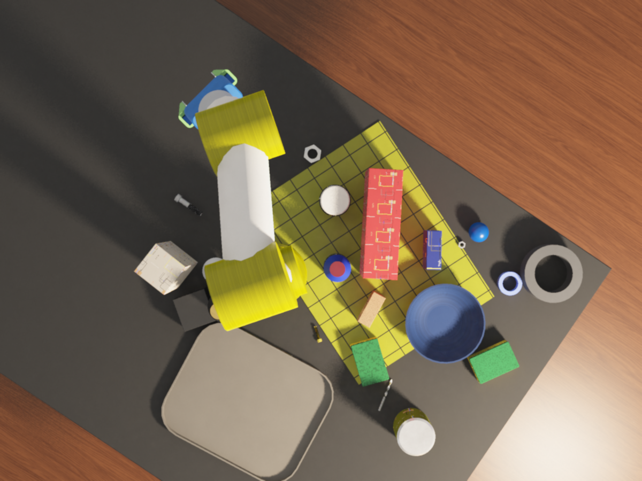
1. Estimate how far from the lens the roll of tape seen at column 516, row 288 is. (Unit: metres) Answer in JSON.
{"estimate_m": 2.08}
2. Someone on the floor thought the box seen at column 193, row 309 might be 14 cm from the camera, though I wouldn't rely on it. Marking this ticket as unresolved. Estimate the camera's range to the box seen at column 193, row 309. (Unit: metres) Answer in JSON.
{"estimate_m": 2.05}
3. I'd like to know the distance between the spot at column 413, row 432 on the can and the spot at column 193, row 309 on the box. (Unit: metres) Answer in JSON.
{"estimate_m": 0.49}
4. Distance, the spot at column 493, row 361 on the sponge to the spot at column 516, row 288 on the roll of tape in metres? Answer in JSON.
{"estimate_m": 0.15}
